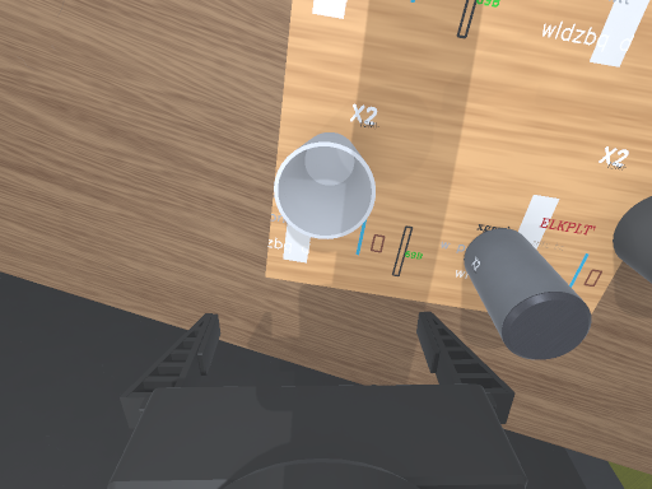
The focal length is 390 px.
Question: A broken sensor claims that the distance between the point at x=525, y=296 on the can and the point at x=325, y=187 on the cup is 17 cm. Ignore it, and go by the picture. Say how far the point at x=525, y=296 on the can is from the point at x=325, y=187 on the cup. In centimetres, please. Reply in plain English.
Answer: Around 19.4 cm, point to point.

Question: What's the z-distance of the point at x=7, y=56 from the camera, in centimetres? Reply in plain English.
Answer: I'd say 34.6 cm.

